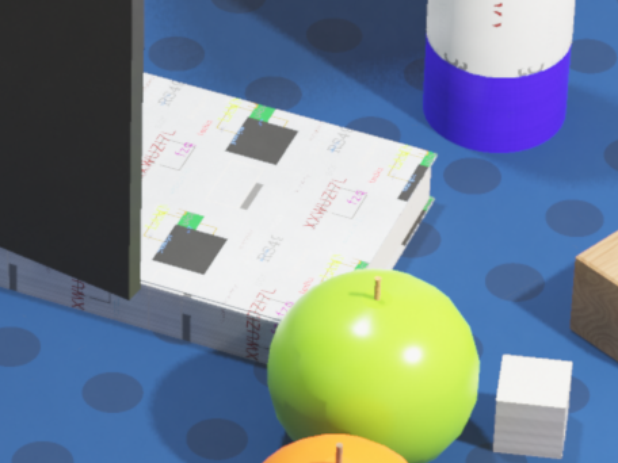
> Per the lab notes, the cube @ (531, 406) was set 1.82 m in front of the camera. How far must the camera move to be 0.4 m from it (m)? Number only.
1.42
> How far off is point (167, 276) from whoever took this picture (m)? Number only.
1.87
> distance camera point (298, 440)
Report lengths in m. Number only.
1.8
